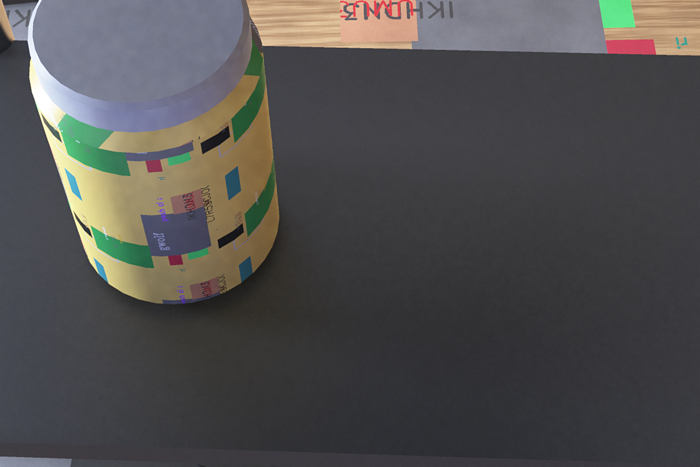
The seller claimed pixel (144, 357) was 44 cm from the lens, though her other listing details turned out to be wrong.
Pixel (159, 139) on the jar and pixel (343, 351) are 12.6 cm apart.
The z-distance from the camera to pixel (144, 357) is 51.7 cm.
